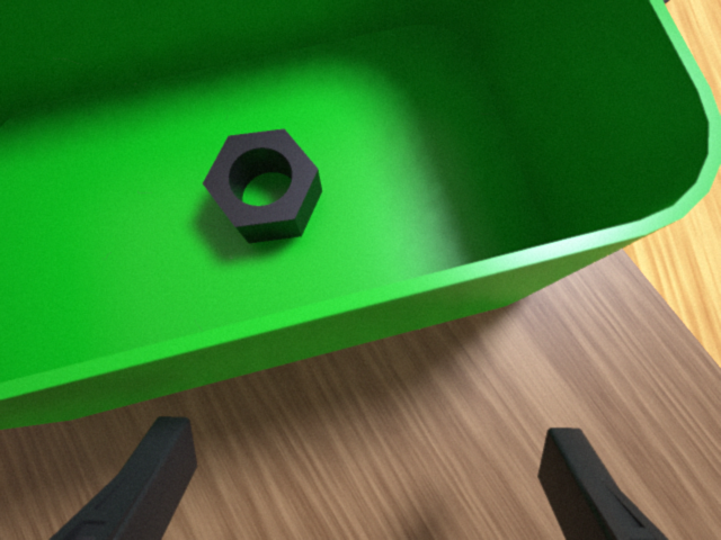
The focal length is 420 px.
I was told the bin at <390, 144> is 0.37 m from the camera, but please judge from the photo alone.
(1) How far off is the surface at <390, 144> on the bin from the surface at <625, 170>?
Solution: 0.095 m.
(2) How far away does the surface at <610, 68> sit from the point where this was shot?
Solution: 0.121 m.
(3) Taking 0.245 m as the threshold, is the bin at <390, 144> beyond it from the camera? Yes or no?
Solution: No.
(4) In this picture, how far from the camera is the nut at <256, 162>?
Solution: 0.174 m.
